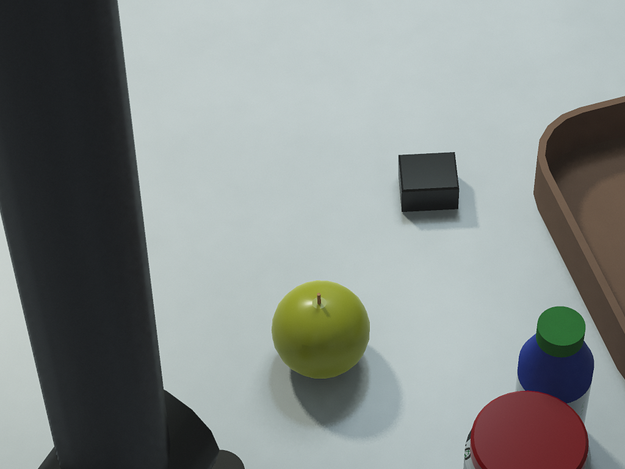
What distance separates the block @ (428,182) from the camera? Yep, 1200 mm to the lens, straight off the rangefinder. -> 1200 mm
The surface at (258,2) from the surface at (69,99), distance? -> ~750 mm
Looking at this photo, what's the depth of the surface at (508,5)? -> ~1345 mm
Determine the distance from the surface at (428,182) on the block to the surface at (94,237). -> ~537 mm
